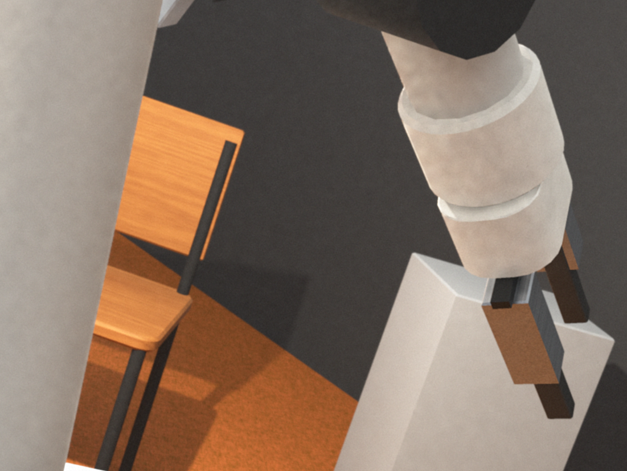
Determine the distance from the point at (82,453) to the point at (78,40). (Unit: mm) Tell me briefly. They're about 2450mm apart.
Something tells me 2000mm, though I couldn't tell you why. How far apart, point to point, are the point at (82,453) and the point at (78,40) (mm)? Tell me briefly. Roughly 2450mm.
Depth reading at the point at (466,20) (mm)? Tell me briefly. Depth: 484mm.
